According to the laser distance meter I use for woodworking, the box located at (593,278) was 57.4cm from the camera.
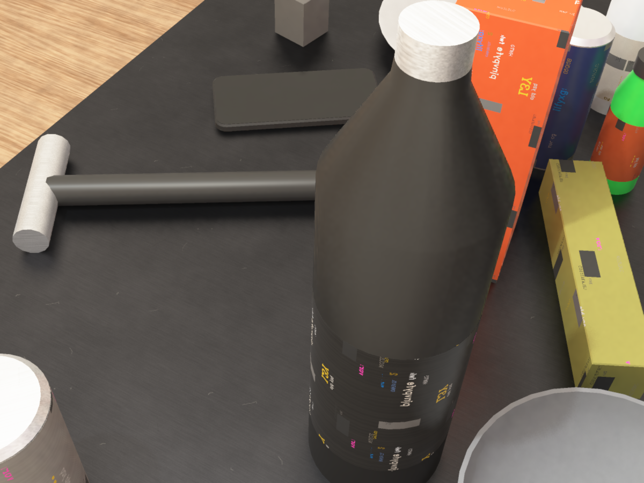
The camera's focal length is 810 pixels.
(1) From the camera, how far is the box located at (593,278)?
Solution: 57.4cm
